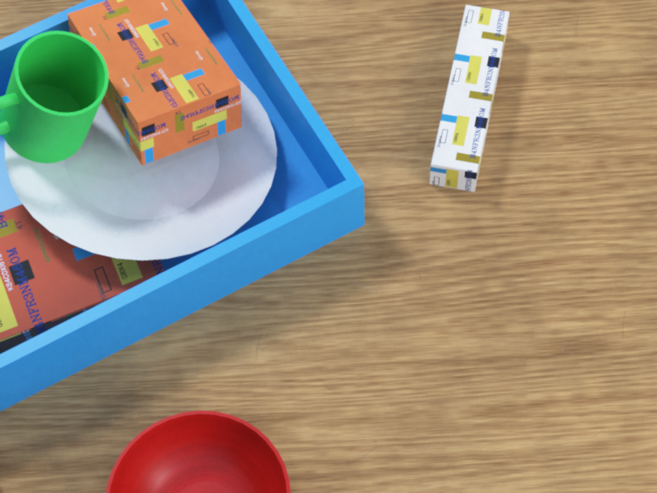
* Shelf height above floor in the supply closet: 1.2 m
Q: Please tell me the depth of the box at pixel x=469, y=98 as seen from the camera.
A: around 1.34 m
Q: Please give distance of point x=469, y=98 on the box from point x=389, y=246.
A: around 0.16 m
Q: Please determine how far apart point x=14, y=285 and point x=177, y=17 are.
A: around 0.28 m
